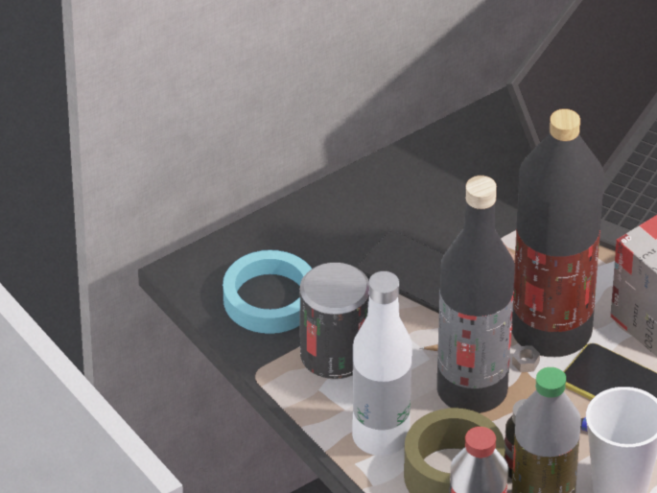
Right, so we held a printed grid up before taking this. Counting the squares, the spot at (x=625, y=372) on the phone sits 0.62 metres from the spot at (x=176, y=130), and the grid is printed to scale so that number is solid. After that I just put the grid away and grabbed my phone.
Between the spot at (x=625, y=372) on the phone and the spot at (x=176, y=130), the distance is 0.62 metres.
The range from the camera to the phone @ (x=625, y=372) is 4.58 metres.
